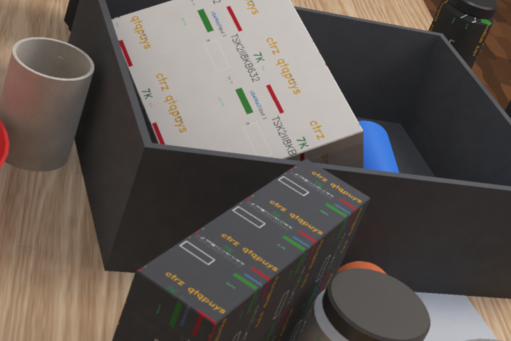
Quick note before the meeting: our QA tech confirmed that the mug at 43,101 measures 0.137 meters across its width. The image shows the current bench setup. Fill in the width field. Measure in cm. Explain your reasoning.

True size = 13.7 cm, as given
There's nothing to calculate: the width is 13.7 cm.
